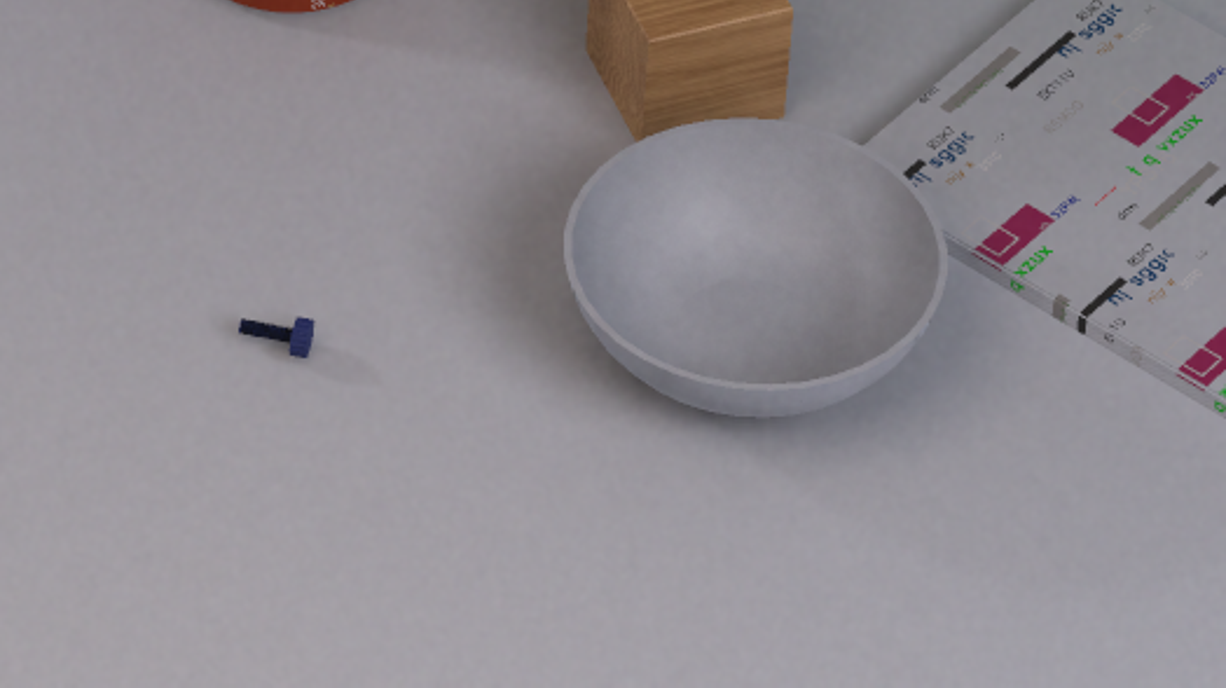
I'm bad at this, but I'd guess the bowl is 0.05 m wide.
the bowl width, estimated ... 0.14 m
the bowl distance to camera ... 3.65 m
